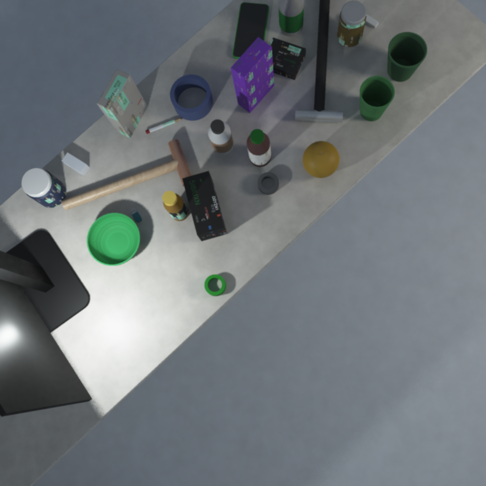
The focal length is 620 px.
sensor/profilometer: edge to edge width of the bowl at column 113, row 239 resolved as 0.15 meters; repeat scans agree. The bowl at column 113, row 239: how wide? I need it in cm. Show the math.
Actual span: about 15.0 cm, as given
There's nothing to calculate: the width is 15.0 cm.
